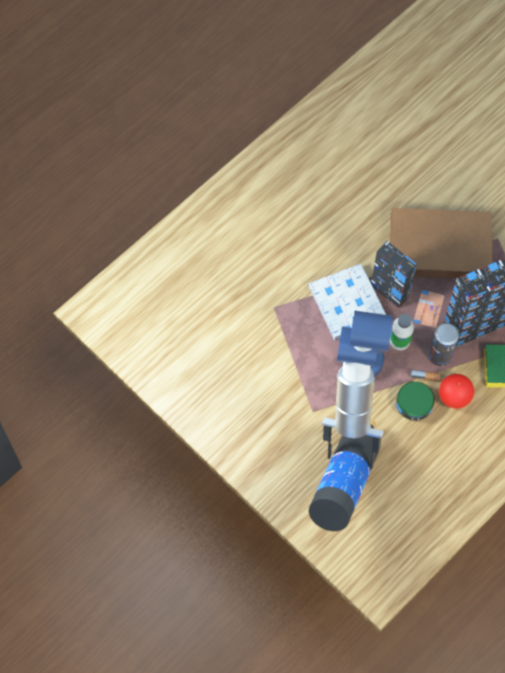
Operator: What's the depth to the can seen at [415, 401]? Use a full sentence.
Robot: Measured from the camera, the can seen at [415, 401] is 3.21 m away.
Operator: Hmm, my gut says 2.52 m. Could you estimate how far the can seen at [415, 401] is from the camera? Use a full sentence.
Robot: The depth of the can seen at [415, 401] is 3.21 m.
